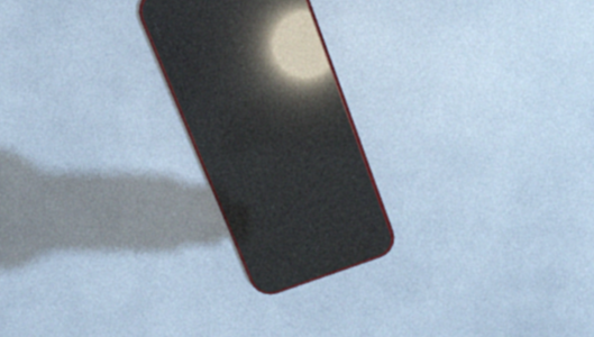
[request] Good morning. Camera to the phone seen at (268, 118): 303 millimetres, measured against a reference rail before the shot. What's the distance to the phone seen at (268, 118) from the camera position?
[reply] 303 millimetres
